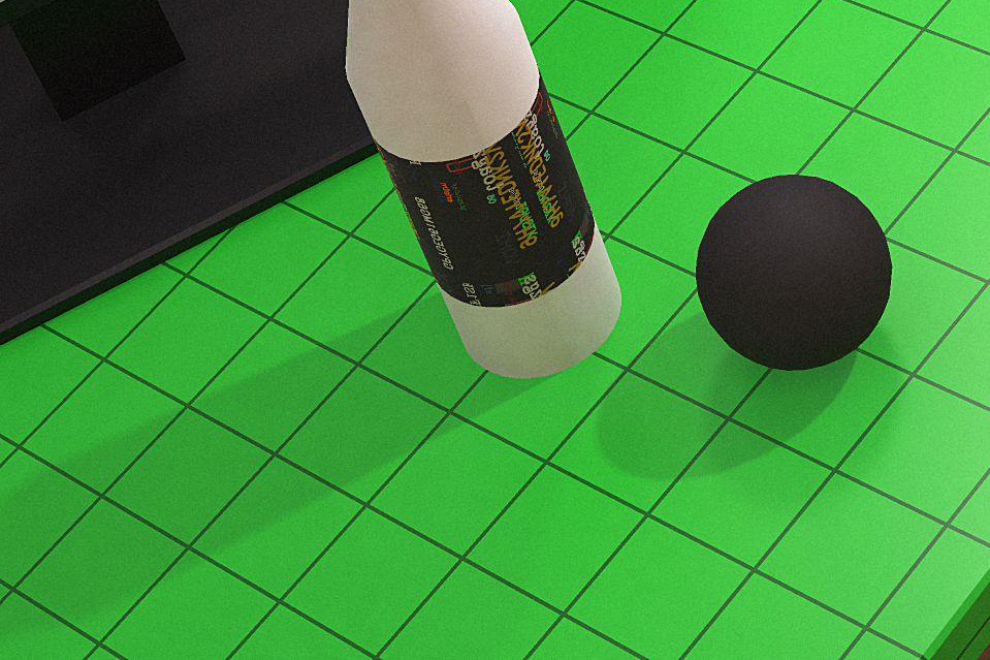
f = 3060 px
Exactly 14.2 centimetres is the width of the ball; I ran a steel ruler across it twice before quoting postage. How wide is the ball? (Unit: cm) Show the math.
True size = 14.2 cm (your figure)
There's nothing to calculate: the width is 14.2 cm.
